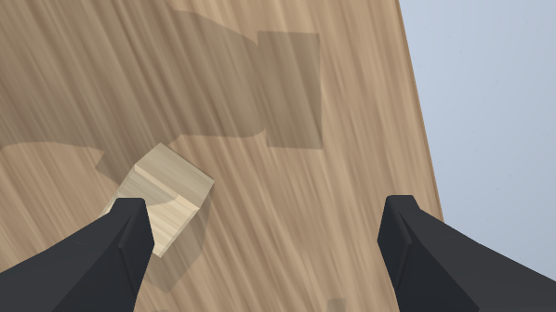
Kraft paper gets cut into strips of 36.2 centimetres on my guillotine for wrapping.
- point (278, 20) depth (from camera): 14.2 centimetres
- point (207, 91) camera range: 15.3 centimetres
